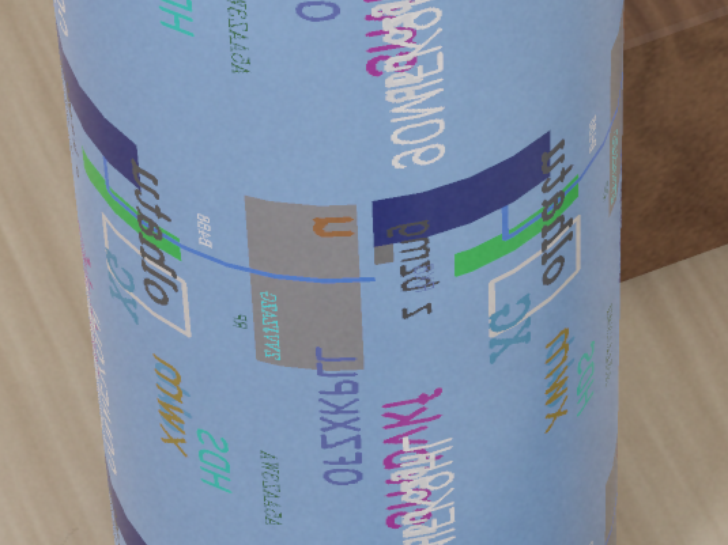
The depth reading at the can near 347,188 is 0.453m.
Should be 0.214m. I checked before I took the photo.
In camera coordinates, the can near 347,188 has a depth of 0.214m.
